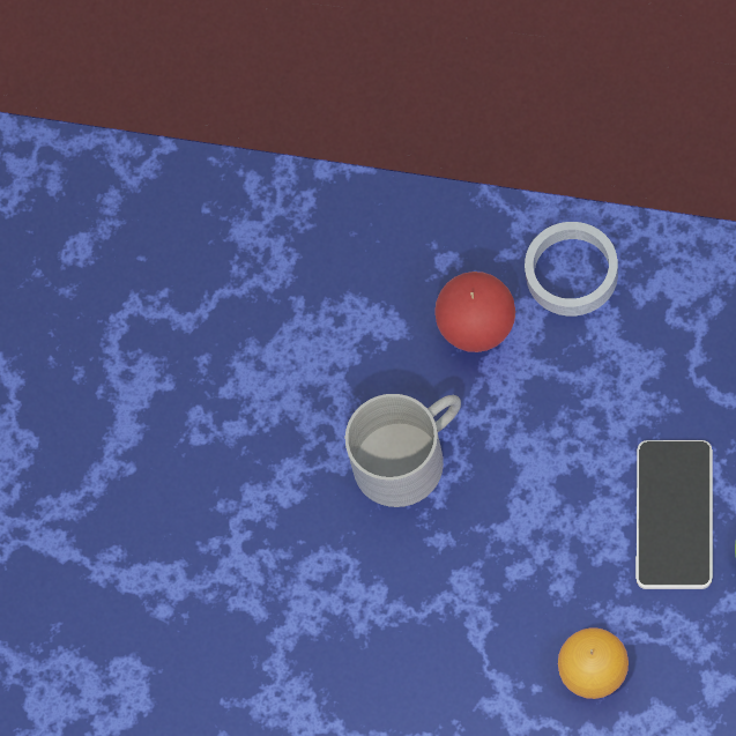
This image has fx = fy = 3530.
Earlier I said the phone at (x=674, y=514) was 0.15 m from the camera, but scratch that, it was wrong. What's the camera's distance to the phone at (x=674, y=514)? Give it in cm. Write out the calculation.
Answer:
Physical size ≈ 15.0 cm
Endpoints: (674, 440), (674, 588)
Apparent size = 588 − 440 = 148 px
Depth = focal length × physical size ÷ apparent size = 3530 × 15.0 ÷ 148 = 357.8 cm
